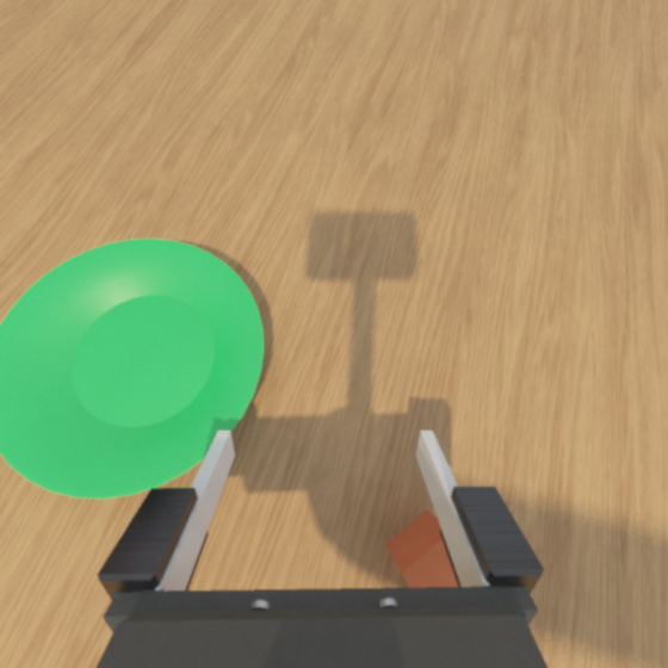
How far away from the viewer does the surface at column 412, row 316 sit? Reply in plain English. 0.187 m from the camera.
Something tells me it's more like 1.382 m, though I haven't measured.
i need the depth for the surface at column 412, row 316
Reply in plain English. I'd estimate 0.187 m.
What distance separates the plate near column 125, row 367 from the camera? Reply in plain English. 0.161 m or so.
